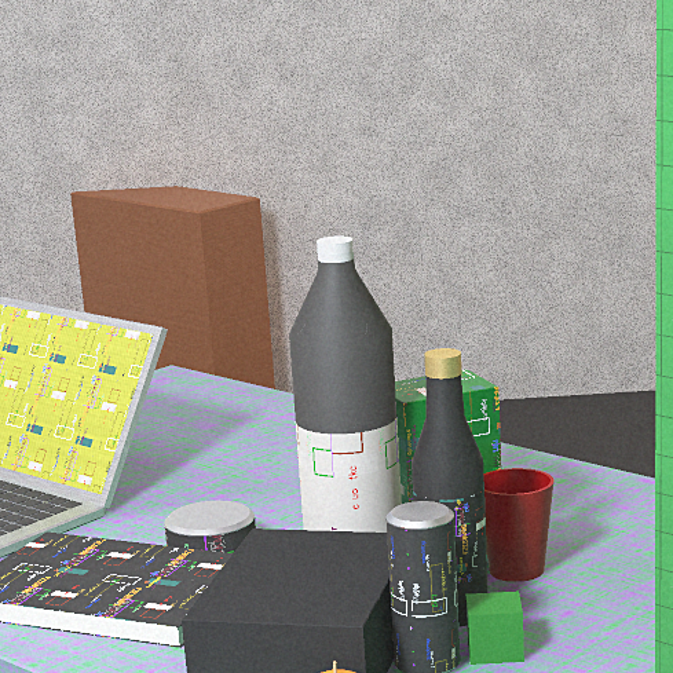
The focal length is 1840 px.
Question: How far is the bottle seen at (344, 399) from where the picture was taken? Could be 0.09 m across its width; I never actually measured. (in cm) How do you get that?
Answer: Real size ≈ 8.5 cm
Edge pixels: (293, 388), (393, 382)
Size in the image = √((393 - 293)² + (388 - 382)²) = 100 px
Distance from the camera = focal length × real size / size in the image = 1840 × 8.5 / 100 = 156.4 cm
